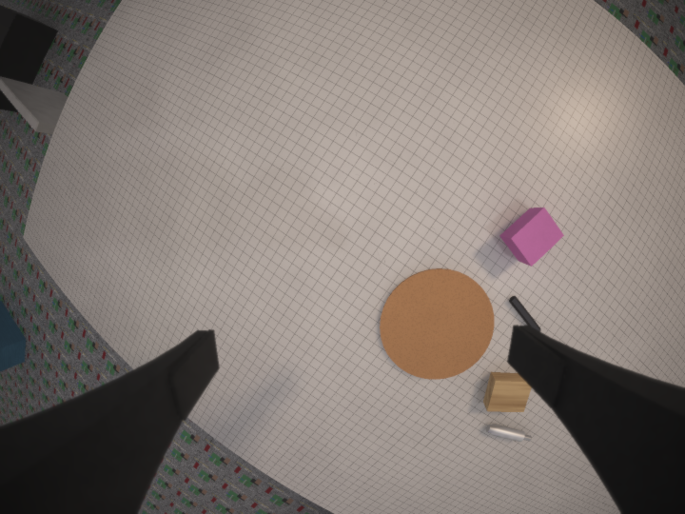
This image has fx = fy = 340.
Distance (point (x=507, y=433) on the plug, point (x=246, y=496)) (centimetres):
145.1
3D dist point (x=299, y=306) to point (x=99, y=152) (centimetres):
28.9
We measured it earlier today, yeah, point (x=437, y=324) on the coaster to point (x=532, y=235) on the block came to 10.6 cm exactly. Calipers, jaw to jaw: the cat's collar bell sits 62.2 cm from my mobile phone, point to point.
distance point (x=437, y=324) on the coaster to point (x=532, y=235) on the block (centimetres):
10.6
